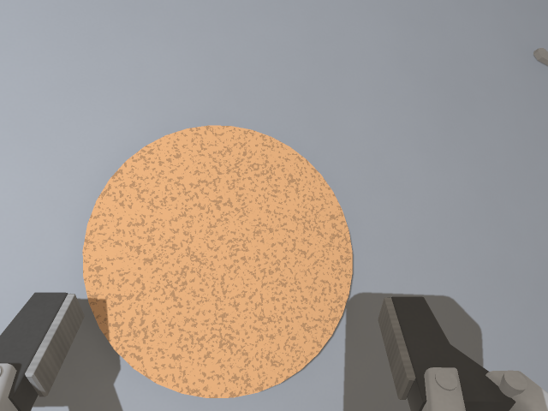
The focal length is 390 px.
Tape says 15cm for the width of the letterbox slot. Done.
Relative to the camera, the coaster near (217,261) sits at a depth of 13cm.
